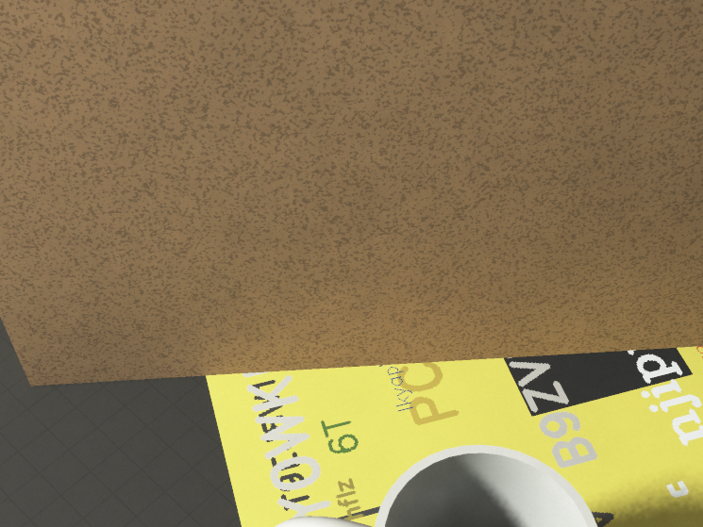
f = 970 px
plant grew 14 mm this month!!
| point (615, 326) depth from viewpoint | 414 mm. |
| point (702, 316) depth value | 413 mm. |
